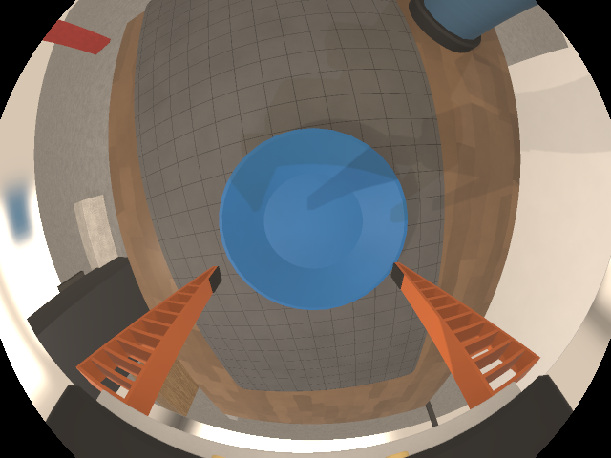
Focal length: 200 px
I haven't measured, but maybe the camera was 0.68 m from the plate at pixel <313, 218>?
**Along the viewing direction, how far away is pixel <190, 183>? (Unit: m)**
0.17

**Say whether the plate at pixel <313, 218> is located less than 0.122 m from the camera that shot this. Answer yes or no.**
No

